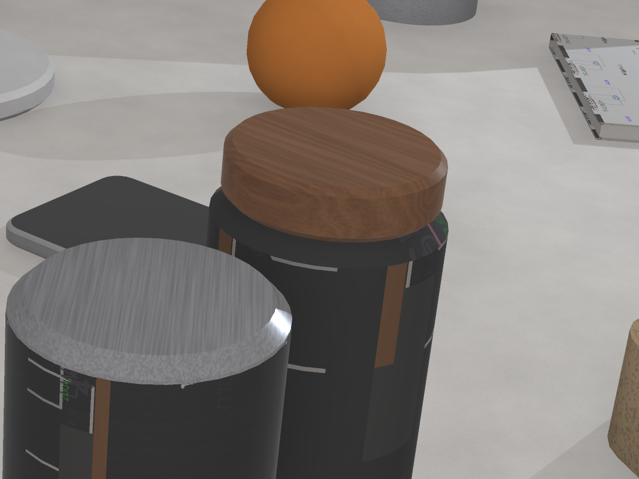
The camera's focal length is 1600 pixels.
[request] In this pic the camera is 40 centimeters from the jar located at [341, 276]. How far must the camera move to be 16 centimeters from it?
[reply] Going by the figure you gave, it's 24 centimeters.
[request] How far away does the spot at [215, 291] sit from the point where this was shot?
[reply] Depth: 37.1 centimeters.
